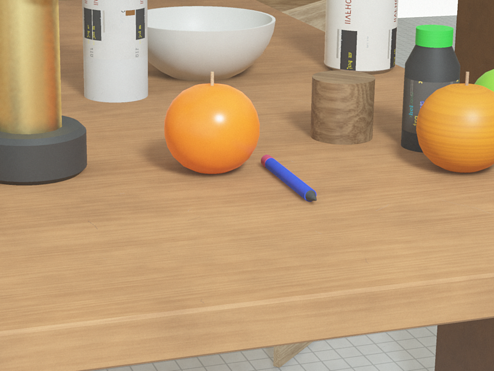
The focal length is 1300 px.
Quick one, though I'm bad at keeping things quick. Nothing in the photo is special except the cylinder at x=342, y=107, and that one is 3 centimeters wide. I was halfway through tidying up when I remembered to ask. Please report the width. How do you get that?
True span = 3.0 cm (given)
No estimate is needed, so the answer is 3.0 cm.
